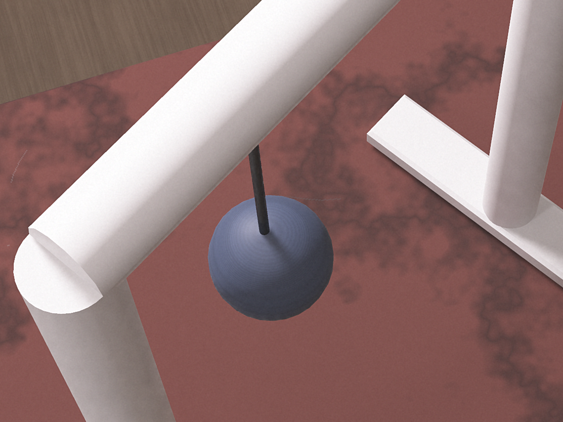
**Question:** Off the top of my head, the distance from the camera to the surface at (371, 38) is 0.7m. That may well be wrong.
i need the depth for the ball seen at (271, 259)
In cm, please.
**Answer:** 51.7 cm.

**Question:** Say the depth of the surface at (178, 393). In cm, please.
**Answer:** 76.2 cm.

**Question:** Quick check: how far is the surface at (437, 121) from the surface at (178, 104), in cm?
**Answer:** 39.9 cm.

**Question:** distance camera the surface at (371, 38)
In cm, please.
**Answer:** 84.2 cm.

